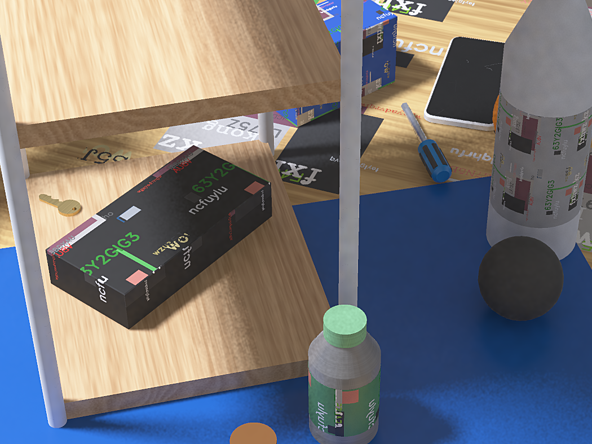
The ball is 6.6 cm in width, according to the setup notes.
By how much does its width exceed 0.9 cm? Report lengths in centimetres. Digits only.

5.7

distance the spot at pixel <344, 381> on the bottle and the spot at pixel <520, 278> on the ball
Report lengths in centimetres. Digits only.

18.8

